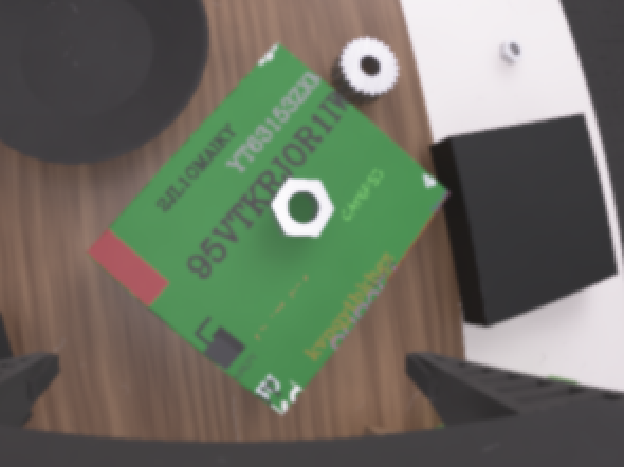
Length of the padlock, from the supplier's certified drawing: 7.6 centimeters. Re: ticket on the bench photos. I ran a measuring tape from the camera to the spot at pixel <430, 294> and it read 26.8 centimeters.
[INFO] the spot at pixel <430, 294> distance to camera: 26.8 centimeters.
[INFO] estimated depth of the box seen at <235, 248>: 21.5 centimeters.
